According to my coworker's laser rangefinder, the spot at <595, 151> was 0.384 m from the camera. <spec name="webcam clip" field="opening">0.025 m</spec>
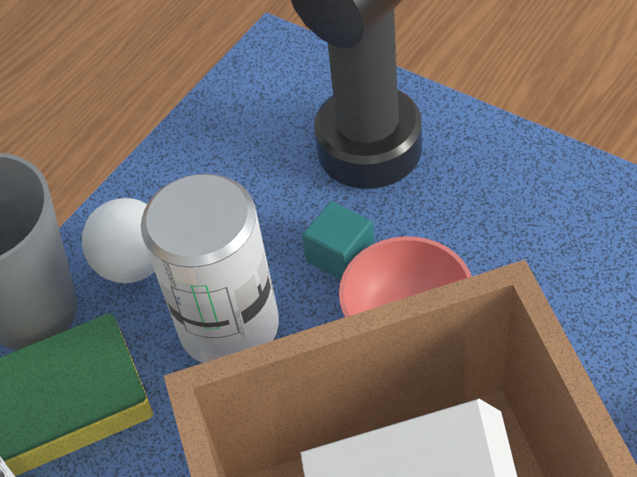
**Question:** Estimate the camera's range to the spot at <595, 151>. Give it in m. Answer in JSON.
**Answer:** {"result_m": 0.384}

